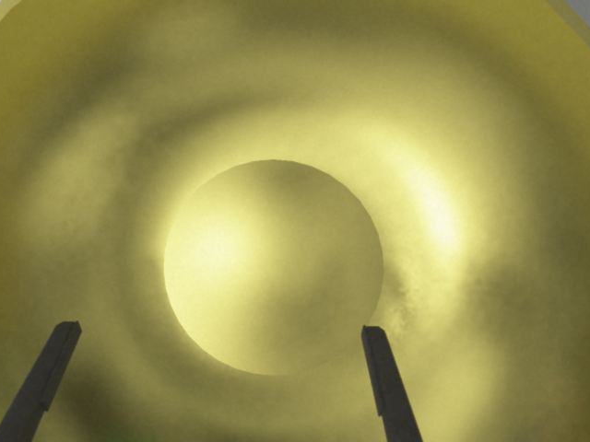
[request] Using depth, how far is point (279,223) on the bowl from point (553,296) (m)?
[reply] Roughly 0.087 m.
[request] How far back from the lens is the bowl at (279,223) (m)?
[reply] Roughly 0.154 m.
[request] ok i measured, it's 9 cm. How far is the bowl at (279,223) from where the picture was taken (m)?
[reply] 0.09 m.
